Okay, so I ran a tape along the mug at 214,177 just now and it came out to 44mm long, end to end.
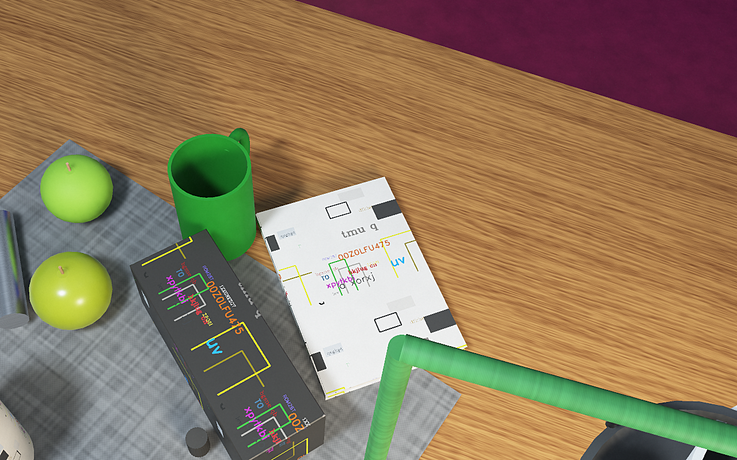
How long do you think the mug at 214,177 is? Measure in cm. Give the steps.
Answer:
Physical size = 4.4 cm (your figure)
No estimate is needed, so the answer is 4.4 cm.
